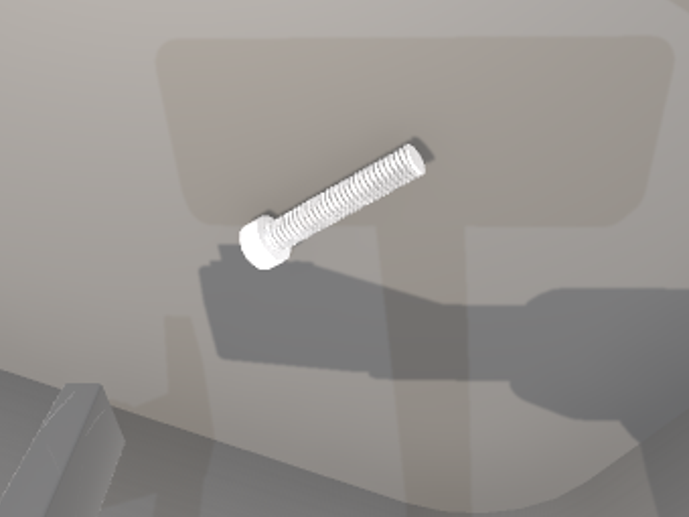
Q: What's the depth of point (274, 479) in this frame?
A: 0.182 m
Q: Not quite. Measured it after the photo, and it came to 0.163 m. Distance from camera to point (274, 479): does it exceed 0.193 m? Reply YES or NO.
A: NO
